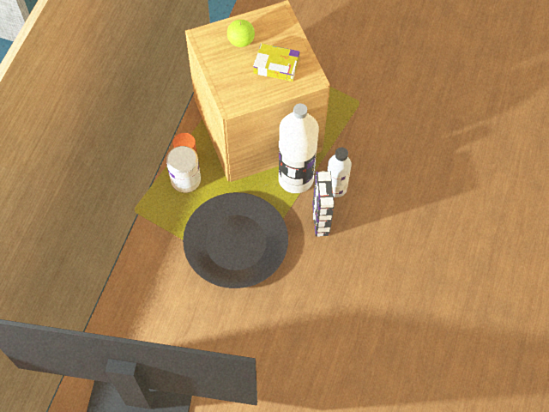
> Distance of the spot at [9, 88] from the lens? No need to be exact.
Around 1.9 meters.
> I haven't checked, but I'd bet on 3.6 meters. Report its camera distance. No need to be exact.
Around 1.9 meters.
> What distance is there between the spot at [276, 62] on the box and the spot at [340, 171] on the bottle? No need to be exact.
Around 0.3 meters.
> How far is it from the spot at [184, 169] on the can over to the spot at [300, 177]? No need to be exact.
Around 0.3 meters.
